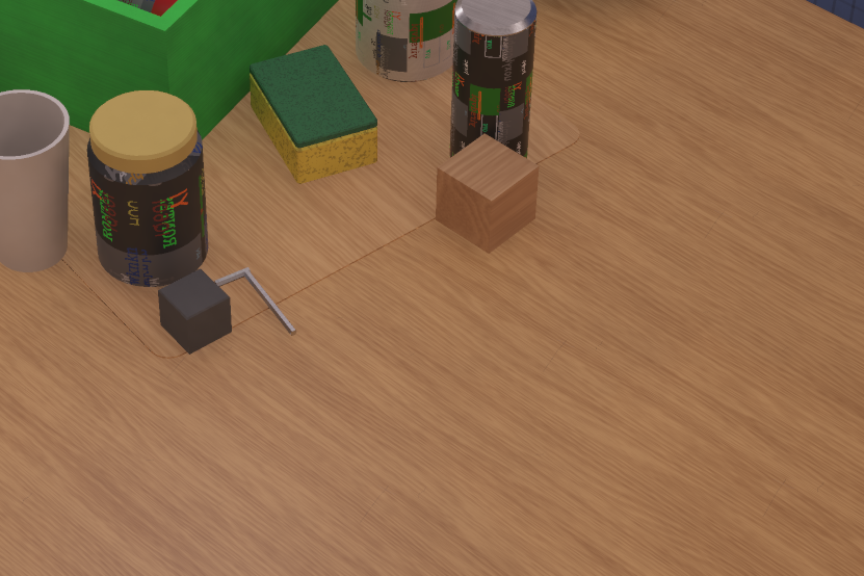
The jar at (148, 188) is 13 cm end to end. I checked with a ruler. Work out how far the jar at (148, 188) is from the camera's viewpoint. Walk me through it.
True span ≈ 13.0 cm (given)
Opposite edges: (141, 90), (154, 286)
Span in the image = √((154 − 141)² + (286 − 90)²) = 196 px
Focal length ≈ 2230 px
Distance from the camera = focal length × true span ÷ span in the image = 2230 × 13.0 ÷ 196 = 147.9 cm
